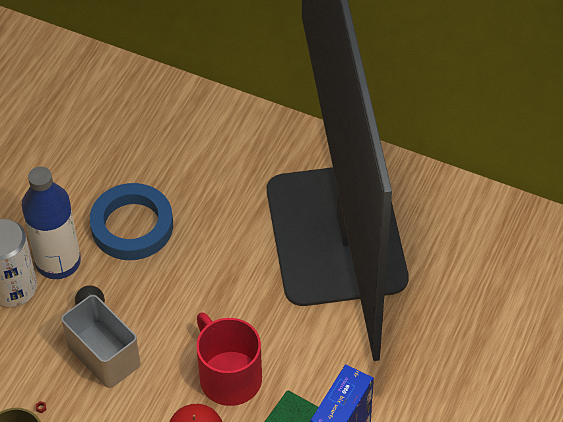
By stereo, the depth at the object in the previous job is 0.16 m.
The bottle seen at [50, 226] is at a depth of 2.18 m.
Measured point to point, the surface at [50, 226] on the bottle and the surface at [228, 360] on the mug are 0.29 m apart.
